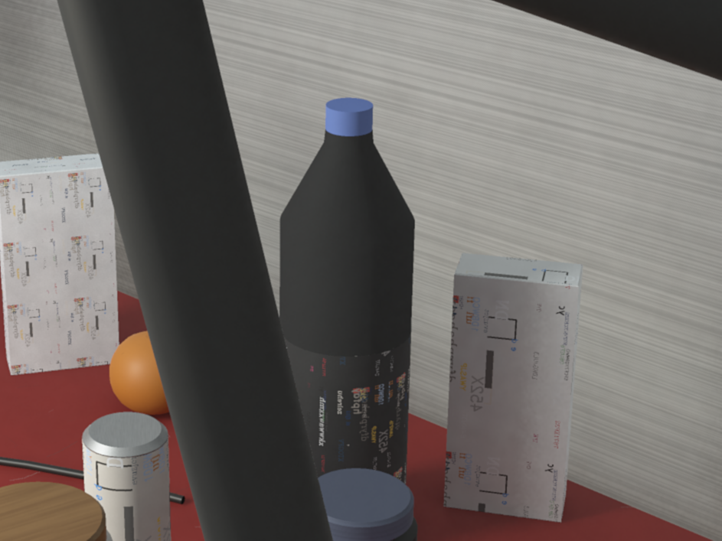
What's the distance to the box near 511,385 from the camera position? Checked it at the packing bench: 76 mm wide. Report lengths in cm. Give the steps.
Actual span ≈ 7.6 cm (from the question)
Edge pixels: (450, 383), (572, 392)
Span in pixels = √((572 − 450)² + (392 − 383)²) = 122 px
Focal length ≈ 1650 px
Distance from the camera = focal length × actual span ÷ span in pixels = 1650 × 7.6 ÷ 122 = 102.8 cm
